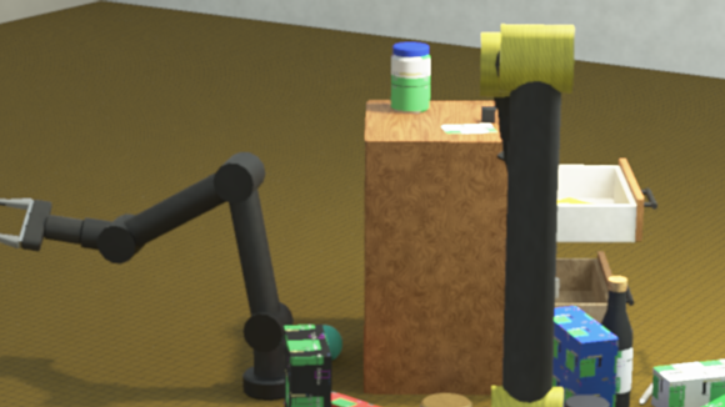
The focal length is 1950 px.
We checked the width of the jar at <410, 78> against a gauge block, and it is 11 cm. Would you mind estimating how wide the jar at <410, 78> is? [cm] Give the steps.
Physical span ≈ 11.0 cm (given)
Answer: 11.0 cm
